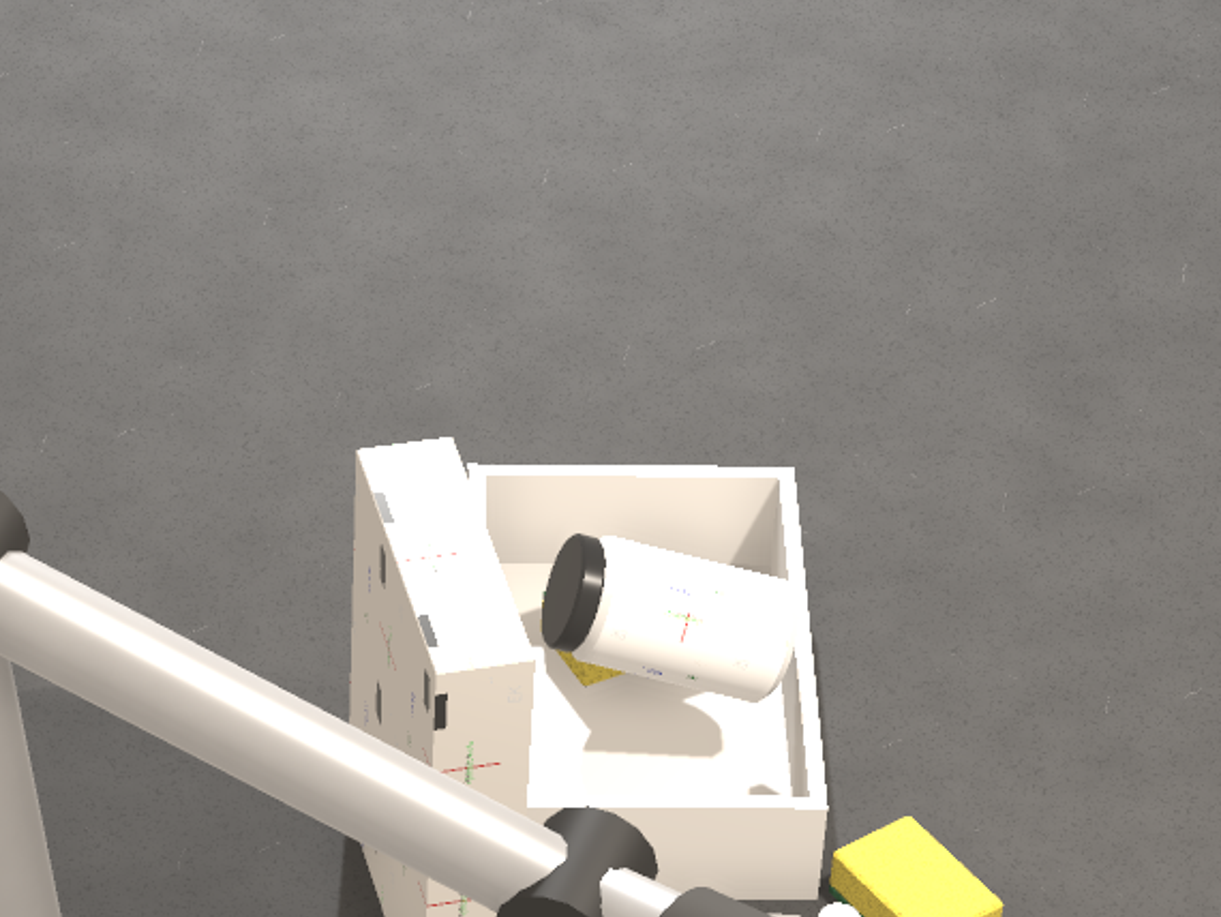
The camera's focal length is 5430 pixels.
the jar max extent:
0.15 m
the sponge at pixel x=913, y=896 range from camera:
3.14 m
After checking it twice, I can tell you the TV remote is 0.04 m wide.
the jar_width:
0.07 m
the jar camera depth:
3.16 m
